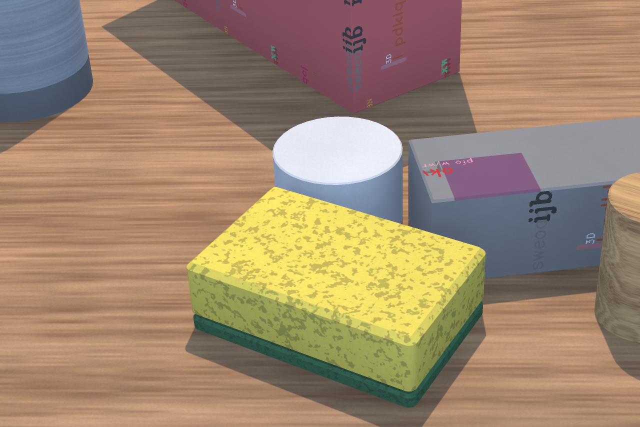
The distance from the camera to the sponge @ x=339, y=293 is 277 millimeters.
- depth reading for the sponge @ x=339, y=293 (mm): 277
